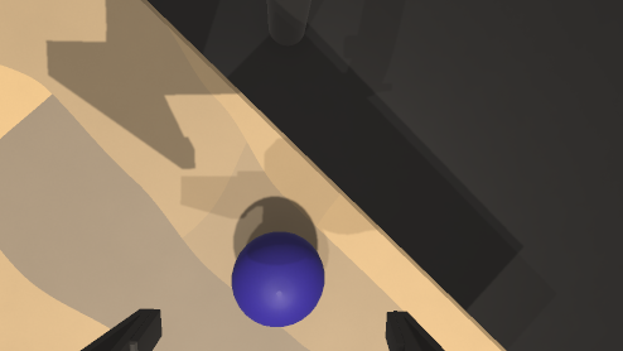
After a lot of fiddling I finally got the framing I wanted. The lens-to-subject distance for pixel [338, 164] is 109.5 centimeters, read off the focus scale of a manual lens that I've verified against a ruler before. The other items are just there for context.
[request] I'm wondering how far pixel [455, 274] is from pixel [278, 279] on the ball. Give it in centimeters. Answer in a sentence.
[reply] It comes to 110.3 centimeters.
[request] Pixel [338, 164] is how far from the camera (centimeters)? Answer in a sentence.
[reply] It's 109.5 centimeters, as stated.
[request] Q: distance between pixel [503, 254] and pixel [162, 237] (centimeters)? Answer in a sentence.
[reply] It comes to 117.7 centimeters.
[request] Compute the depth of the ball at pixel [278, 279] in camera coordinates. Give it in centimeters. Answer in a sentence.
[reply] The depth is 16.4 centimeters.
